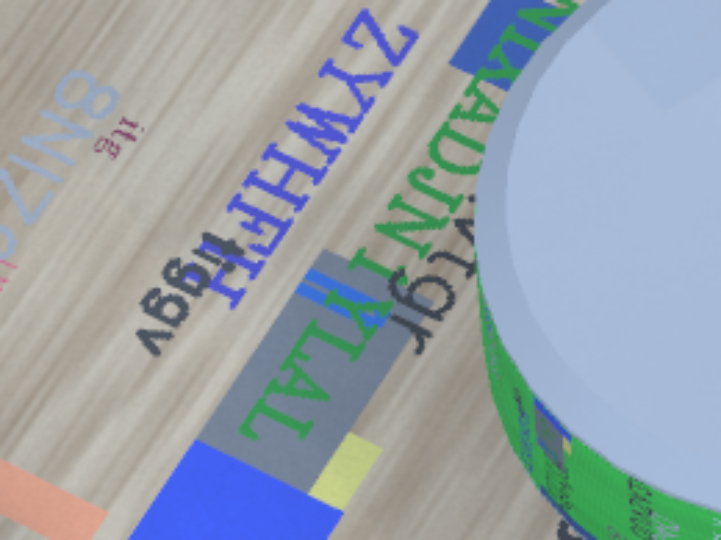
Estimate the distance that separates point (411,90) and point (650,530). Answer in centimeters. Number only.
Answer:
8.3
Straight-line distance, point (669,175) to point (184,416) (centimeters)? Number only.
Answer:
7.2
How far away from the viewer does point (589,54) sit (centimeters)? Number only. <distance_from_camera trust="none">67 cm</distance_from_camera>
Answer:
72.7
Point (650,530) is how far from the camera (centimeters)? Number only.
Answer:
71.2
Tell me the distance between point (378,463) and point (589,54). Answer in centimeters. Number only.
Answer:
5.8
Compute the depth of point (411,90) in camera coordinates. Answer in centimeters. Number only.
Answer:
76.7
